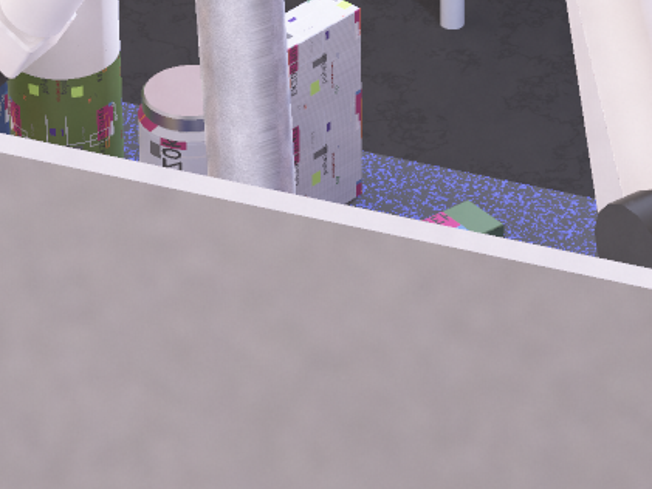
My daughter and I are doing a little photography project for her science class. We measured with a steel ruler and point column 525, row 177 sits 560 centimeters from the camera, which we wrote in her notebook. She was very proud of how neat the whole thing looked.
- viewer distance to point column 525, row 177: 560 centimeters
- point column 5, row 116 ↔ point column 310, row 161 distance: 25 centimeters
